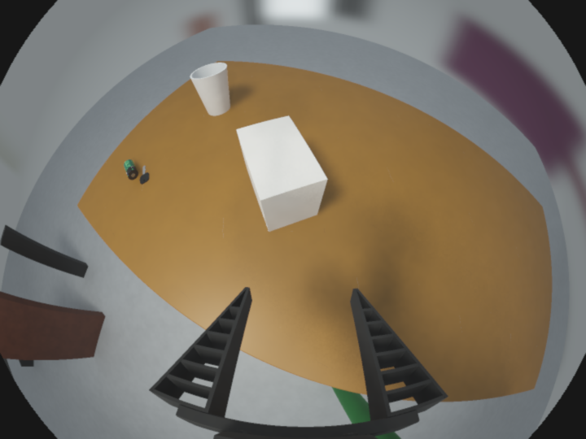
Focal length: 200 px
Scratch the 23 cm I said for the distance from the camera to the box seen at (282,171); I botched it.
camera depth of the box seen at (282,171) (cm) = 22.4
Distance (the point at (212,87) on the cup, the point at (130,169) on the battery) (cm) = 24.7
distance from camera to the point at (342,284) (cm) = 26.9
